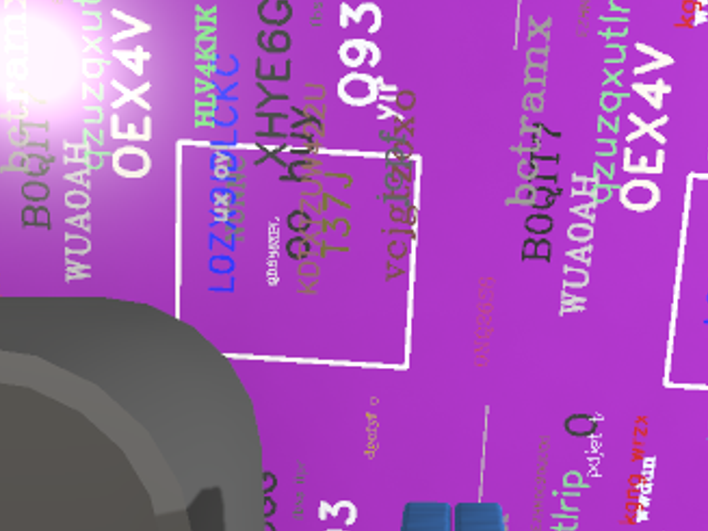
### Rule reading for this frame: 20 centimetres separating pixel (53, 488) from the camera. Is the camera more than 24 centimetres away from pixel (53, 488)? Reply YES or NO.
NO

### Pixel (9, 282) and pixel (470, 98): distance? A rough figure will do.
11 centimetres

